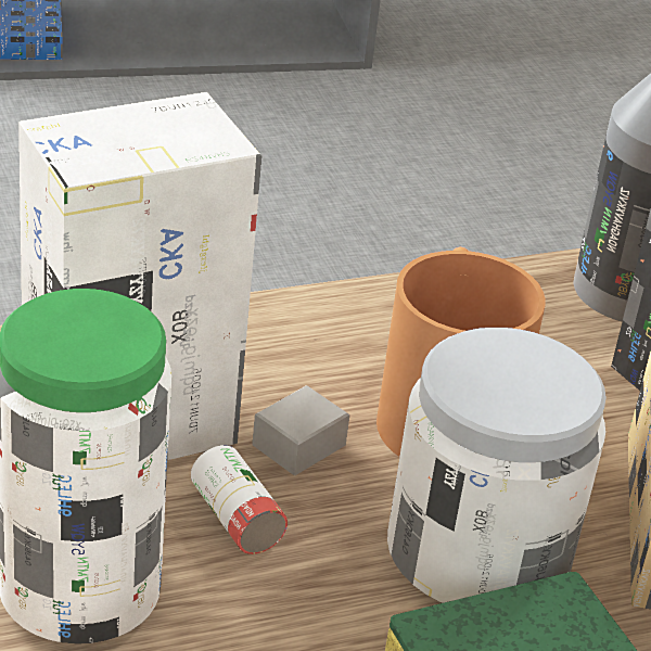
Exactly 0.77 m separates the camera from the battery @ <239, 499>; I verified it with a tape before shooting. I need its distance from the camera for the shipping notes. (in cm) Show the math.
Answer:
Depth ≈ 77.0 cm (from the question)
No estimate is needed, so the answer is 77.0 cm.
